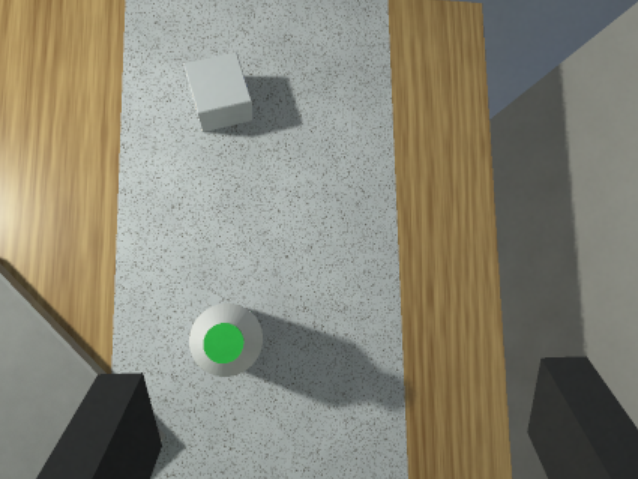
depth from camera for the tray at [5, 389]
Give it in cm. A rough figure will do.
49 cm

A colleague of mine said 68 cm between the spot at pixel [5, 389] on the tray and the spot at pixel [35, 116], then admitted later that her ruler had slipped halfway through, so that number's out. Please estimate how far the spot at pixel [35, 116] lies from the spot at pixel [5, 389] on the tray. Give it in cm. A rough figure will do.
27 cm

